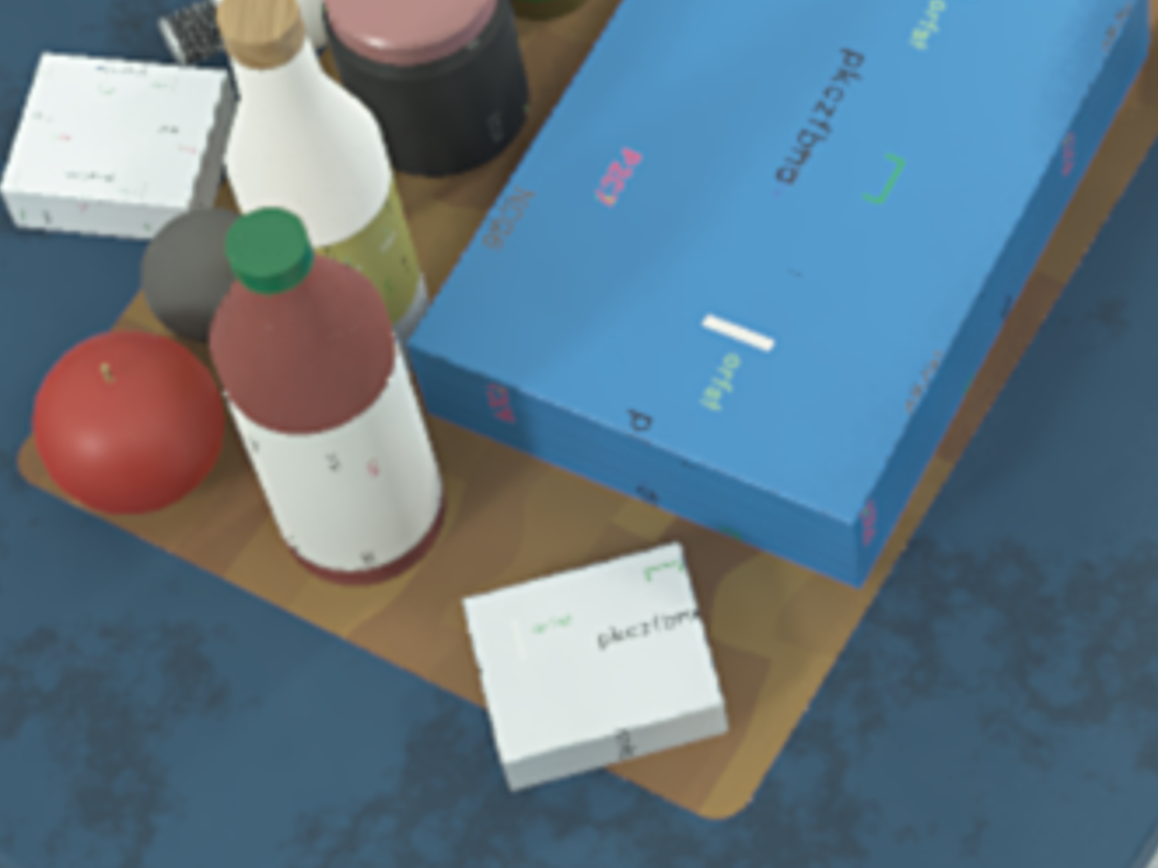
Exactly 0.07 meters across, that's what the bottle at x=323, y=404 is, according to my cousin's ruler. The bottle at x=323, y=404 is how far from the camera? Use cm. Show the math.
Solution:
Actual span ≈ 7.0 cm (given)
Endpoints: (241, 421), (403, 367)
Apparent span = √((403 − 241)² + (421 − 367)²) = 171 px
Focal length ≈ 3710 px
Depth = focal length × actual span ÷ apparent span = 3710 × 7.0 ÷ 171 = 151.9 cm
